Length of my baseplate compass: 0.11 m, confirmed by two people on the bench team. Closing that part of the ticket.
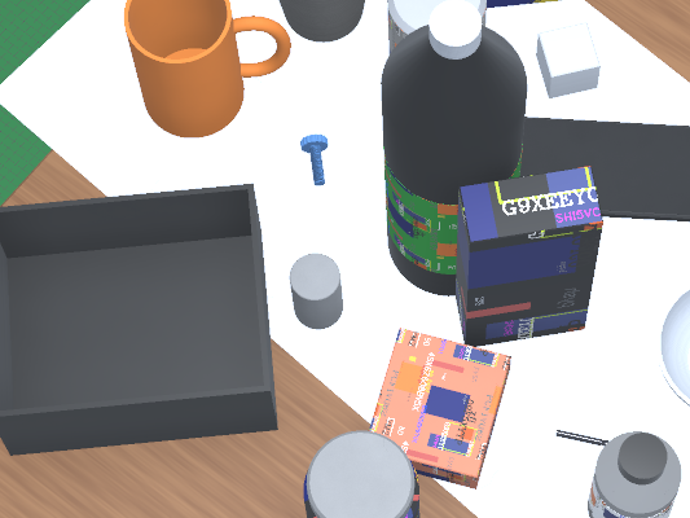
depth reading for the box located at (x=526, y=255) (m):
1.45
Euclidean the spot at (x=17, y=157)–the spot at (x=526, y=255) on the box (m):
1.17
